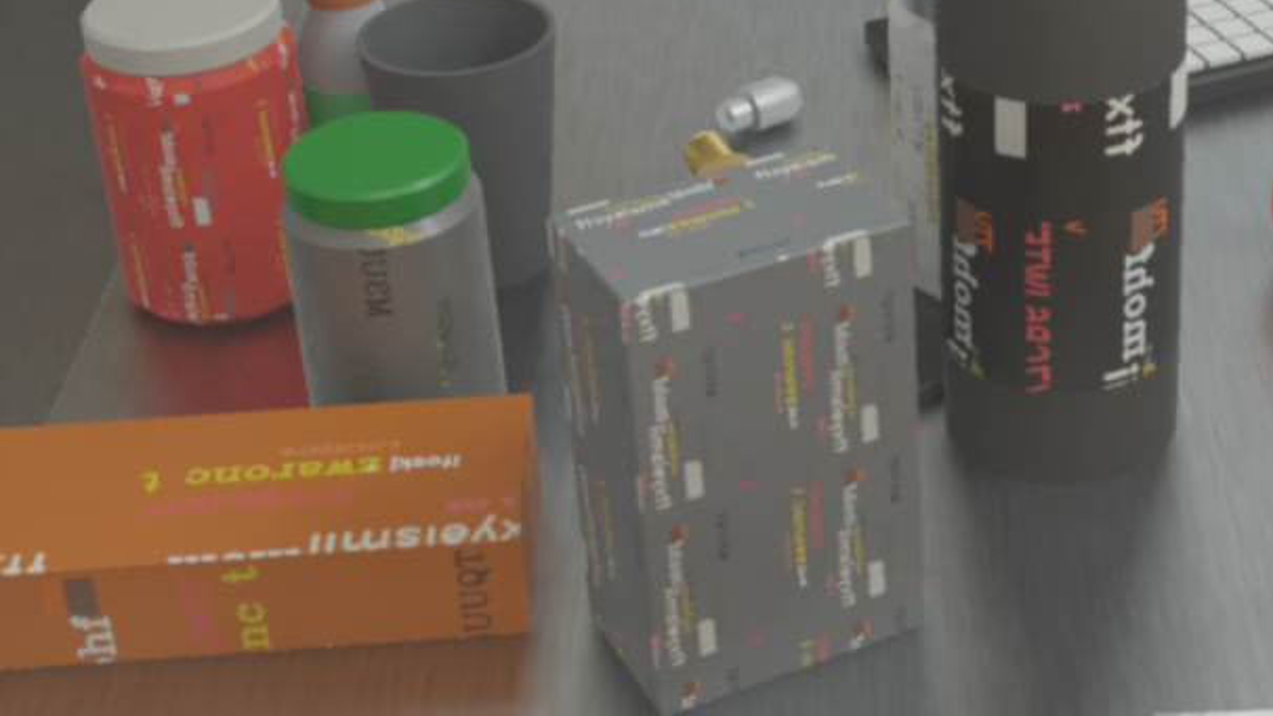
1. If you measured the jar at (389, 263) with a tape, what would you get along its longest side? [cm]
approximately 10.7 centimeters
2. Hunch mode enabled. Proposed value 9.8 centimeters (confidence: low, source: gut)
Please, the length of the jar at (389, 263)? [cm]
approximately 10.7 centimeters
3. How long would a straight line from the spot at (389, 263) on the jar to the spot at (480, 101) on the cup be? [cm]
approximately 11.8 centimeters
